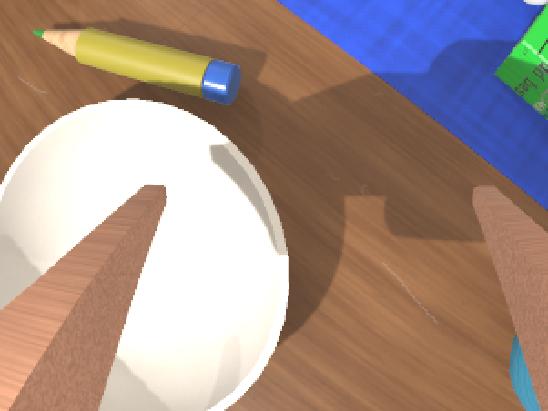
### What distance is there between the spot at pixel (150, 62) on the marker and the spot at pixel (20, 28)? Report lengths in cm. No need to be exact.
10 cm.

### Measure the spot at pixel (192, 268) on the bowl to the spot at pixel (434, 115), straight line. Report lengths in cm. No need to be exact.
11 cm.

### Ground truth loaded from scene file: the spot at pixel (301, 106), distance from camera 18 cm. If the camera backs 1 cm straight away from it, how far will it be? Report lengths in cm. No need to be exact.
19 cm.

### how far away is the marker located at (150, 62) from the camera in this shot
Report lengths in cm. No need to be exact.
17 cm.

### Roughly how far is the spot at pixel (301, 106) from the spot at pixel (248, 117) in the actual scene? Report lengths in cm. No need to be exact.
2 cm.

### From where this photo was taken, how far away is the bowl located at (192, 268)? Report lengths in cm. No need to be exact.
17 cm.

